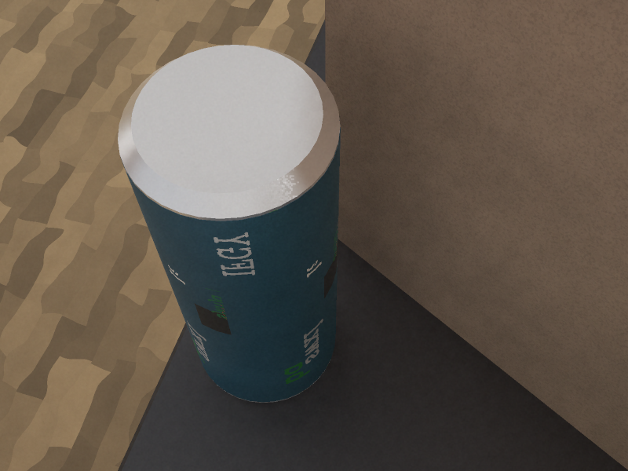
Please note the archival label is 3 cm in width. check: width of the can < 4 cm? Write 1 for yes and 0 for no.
0

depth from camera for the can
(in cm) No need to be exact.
16 cm

